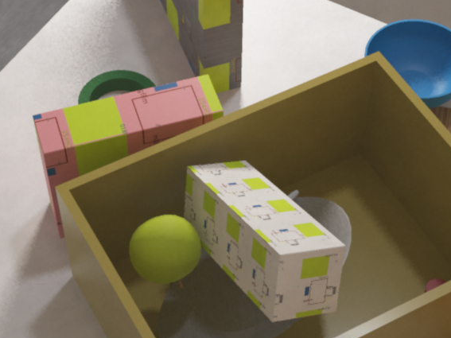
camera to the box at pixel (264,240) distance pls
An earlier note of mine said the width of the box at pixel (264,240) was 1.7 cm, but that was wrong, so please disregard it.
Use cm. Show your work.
Real span ≈ 9.7 cm
Edges: (230, 276), (293, 201)
Apparent span = √((293 - 230)² + (276 - 201)²) = 98 px
Focal length ≈ 1120 px
Depth = focal length · real span / apparent span = 1120 · 9.7 / 98 = 110.9 cm
